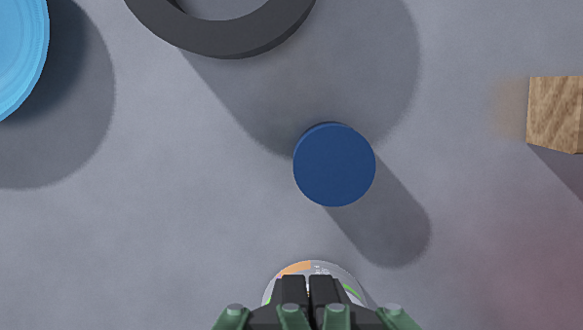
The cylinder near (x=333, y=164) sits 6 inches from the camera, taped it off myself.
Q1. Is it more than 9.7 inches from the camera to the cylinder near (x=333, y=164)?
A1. No.

